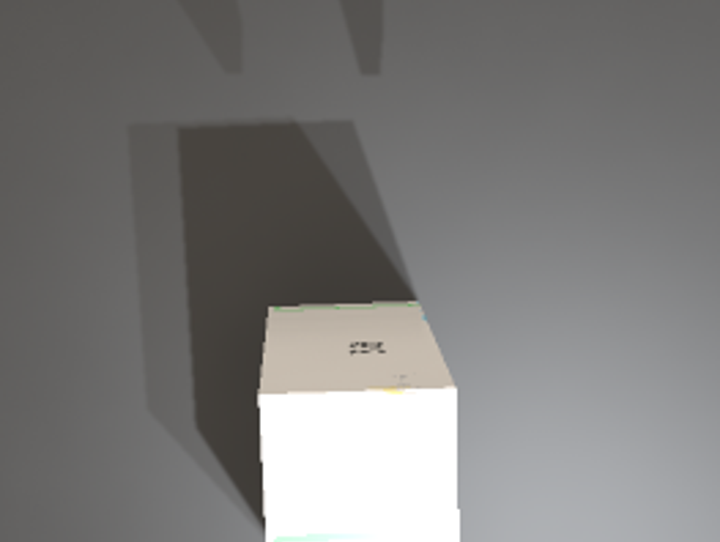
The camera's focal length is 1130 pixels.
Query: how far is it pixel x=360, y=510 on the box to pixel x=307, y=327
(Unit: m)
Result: 0.06 meters
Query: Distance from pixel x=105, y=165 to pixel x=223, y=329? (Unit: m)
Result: 0.055 meters
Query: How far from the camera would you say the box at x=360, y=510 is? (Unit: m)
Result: 0.239 meters
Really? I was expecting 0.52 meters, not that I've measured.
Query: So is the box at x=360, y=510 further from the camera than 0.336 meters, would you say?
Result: nope
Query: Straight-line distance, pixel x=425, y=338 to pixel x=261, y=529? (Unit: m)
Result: 0.087 meters
